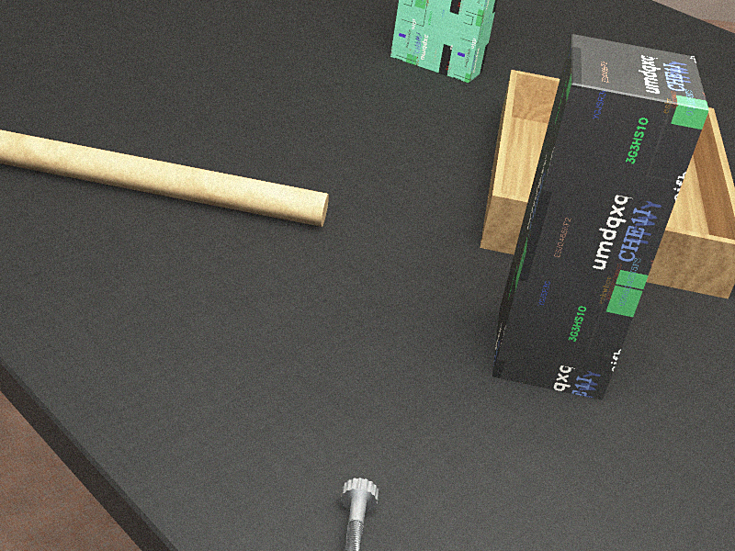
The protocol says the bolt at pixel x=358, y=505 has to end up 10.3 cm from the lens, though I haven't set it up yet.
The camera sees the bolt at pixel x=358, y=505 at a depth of 49 cm.
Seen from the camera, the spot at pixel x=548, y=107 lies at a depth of 89.1 cm.
